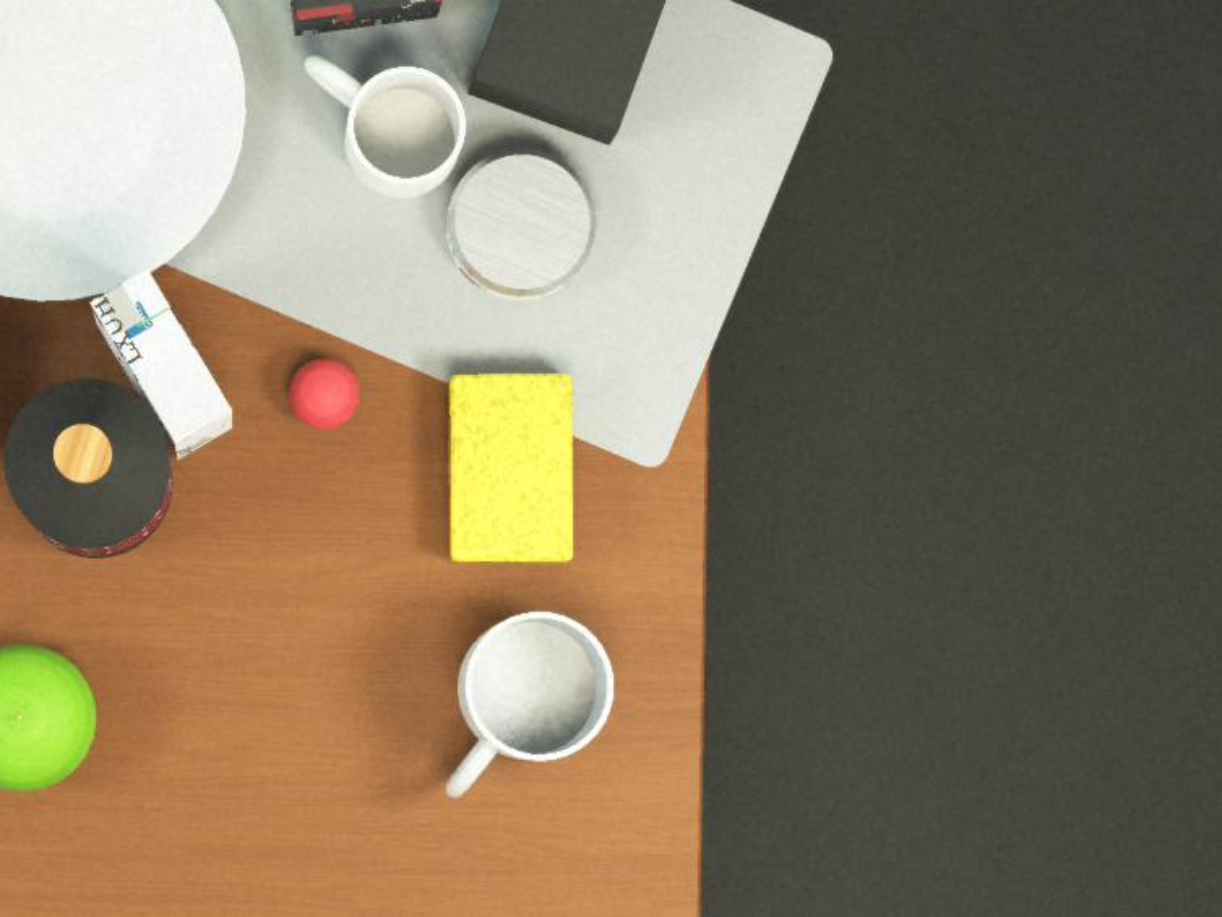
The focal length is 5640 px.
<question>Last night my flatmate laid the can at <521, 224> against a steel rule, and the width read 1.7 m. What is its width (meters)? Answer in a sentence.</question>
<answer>Roughly 0.08 m. The 1.7 m figure must have the wrong number or unit.</answer>
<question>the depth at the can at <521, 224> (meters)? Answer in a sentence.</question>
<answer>The camera is 3.21 m from the can at <521, 224>.</answer>
